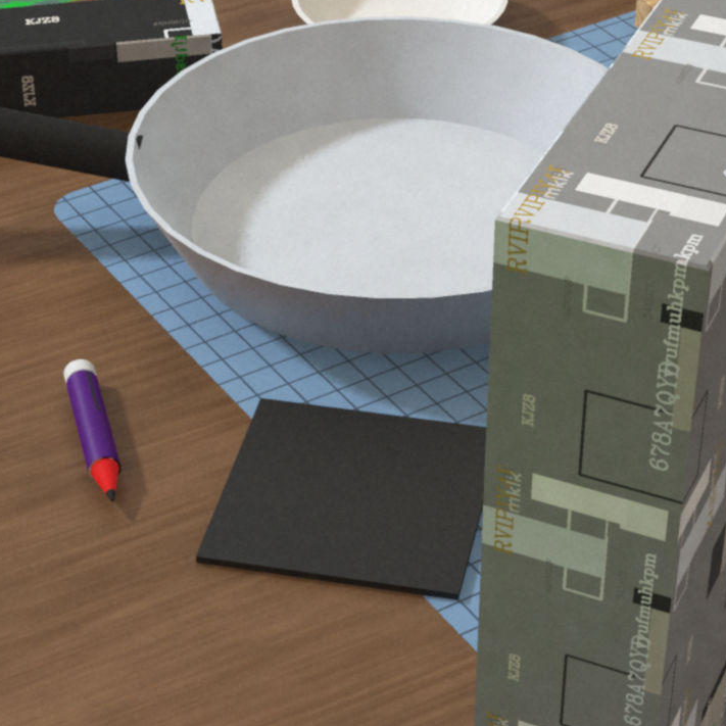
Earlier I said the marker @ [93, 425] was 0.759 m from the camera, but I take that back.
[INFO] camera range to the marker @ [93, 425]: 0.879 m
